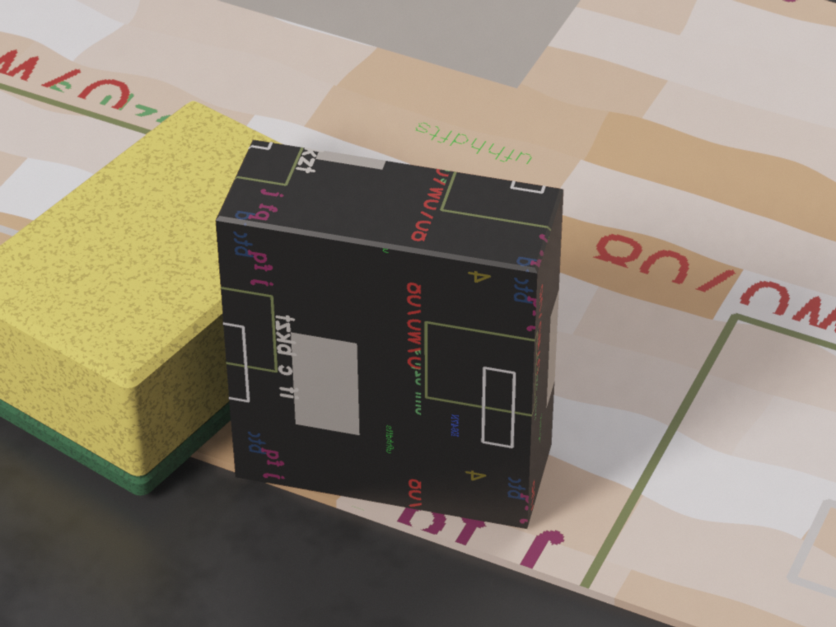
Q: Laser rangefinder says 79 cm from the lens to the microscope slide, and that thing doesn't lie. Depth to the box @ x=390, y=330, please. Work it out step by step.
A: Physical size ~ 8.0 cm
Edge pixels: (222, 307), (555, 360)
Apparent size = sqrt((555 - 222)**2 + (360 - 307)**2) = 337 px
Focal length ~ 2530 px
Distance = focal length * physical size / apparent size = 2530 * 8.0 / 337 = 60.1 cm
